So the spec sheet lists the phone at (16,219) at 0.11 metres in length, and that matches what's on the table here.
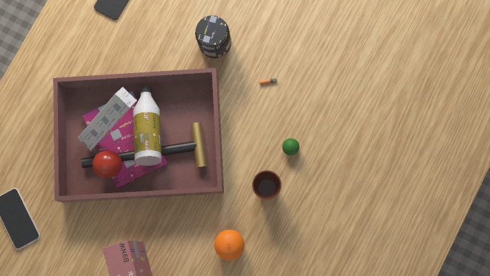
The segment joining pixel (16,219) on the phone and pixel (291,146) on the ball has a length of 0.54 metres.
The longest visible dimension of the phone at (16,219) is 0.11 metres.
